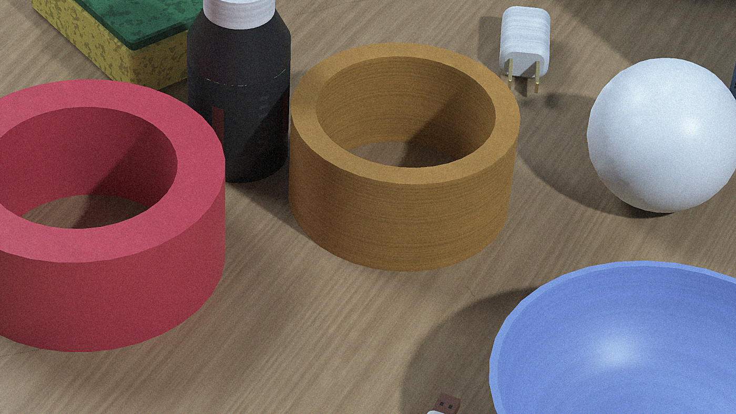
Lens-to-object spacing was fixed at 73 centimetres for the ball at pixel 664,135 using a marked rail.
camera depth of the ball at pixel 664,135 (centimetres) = 73
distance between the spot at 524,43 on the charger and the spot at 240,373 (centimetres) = 24
